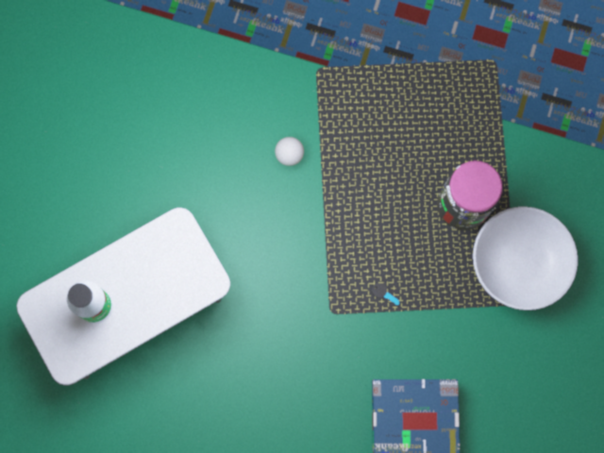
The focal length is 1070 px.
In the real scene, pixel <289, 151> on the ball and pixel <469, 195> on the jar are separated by 0.28 m, point to point.
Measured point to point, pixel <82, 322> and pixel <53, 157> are 0.29 m apart.
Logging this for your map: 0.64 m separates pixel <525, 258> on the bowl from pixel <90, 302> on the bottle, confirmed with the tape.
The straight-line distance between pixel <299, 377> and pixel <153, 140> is 0.42 m.
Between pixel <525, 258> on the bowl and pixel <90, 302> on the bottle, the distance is 0.64 m.
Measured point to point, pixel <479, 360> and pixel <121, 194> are 0.58 m apart.
